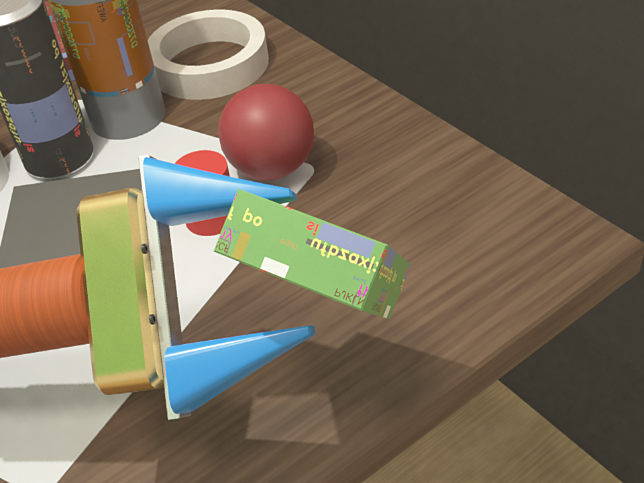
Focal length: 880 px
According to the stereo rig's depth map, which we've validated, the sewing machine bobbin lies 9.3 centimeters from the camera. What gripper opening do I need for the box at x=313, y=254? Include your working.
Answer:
Depth ~ 37.1 cm
Opposite edges: (301, 286), (326, 222)
Span in the image = sqrt((326 - 301)**2 + (286 - 222)**2) = 69 px
Actual span = depth * span in the image / focal length = 37.1 * 69 / 880 = 2.9 cm
